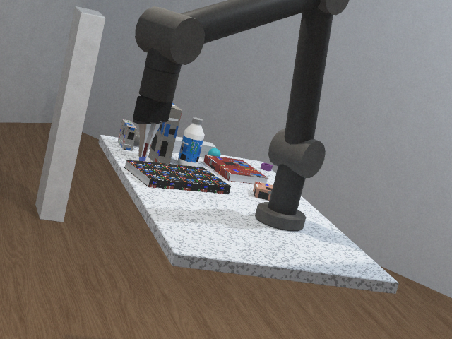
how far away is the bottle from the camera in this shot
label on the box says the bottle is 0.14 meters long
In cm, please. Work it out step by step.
Physical span = 14.0 cm, as given
Edge pixels: (186, 165), (197, 118)
Span in the image = √((197 − 186)² + (165 − 118)²) = 48 px
Focal length ≈ 980 px
Depth = focal length × physical span ÷ span in the image = 980 × 14.0 ÷ 48 = 285.8 cm
